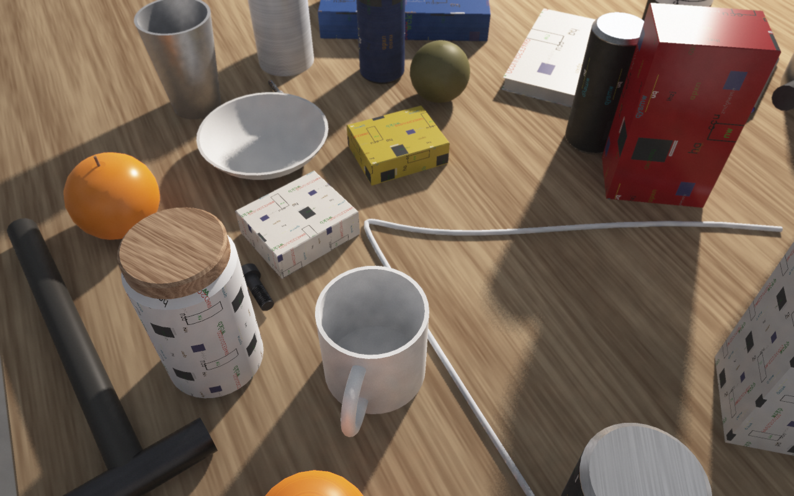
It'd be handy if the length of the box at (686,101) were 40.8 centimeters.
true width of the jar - 7.1 centimeters.
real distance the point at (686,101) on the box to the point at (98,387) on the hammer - 51.5 centimeters.
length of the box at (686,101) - 18 centimeters.
